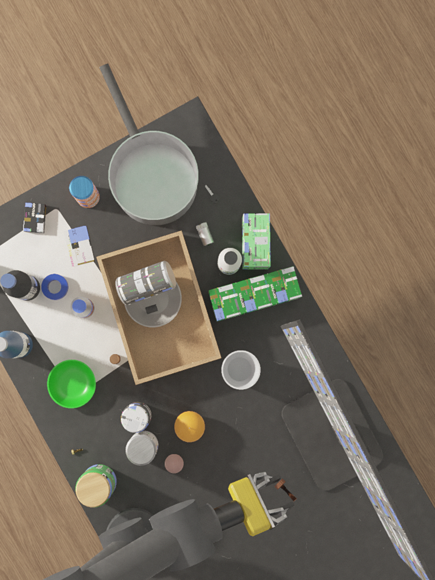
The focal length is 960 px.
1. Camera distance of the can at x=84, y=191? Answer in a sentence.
I'd estimate 2.12 m.
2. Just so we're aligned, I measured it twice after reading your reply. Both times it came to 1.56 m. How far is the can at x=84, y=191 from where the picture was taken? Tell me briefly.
According to the information above, 1.56 m.
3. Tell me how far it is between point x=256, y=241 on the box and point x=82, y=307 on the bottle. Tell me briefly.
0.31 m
